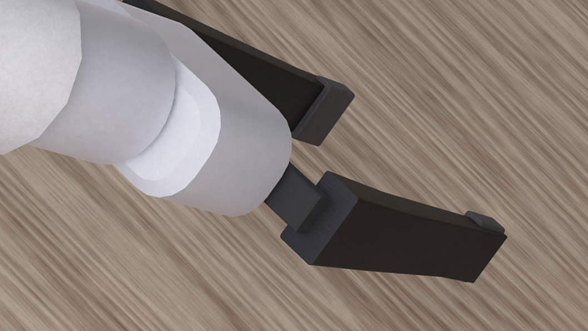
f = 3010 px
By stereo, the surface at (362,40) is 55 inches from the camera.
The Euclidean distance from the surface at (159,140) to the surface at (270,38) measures 14 inches.
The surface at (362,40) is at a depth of 55 inches.
